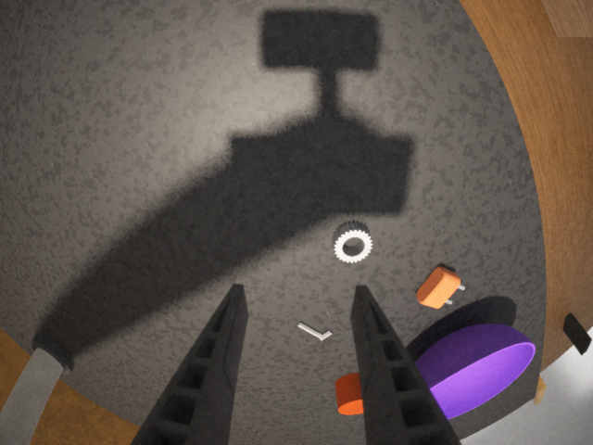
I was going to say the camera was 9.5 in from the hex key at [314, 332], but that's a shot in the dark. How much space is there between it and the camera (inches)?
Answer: That's 9.3 in.
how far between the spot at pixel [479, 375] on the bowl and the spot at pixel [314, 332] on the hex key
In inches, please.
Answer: Straight line: 10.4 in.
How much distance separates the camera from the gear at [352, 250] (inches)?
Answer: Approximately 7.6 in.
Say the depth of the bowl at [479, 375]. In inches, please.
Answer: About 10.7 in.
